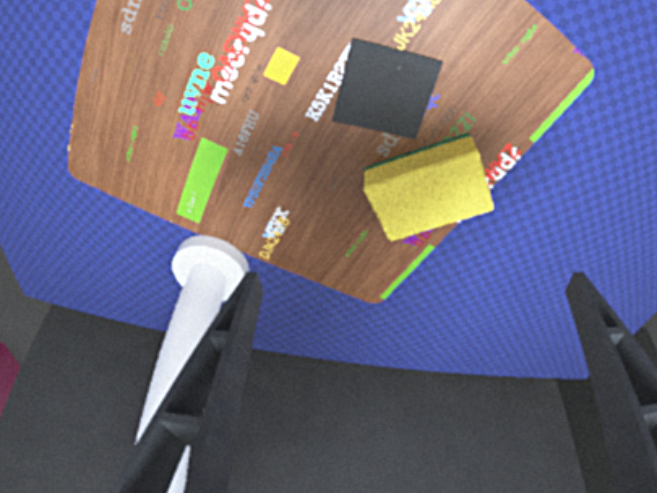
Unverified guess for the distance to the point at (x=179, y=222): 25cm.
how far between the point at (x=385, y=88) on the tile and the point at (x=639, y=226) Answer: 34.8cm
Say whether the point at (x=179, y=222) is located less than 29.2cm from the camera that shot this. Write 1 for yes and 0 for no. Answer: 0
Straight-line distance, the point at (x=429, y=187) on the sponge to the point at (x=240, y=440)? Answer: 47.8cm
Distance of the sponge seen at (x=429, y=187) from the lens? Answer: 33.1cm
